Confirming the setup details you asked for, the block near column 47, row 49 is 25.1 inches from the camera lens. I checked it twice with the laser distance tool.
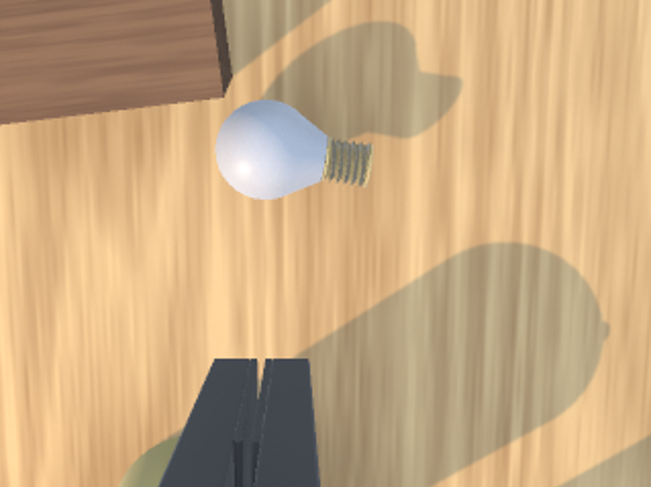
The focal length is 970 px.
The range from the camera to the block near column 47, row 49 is 25.1 inches.
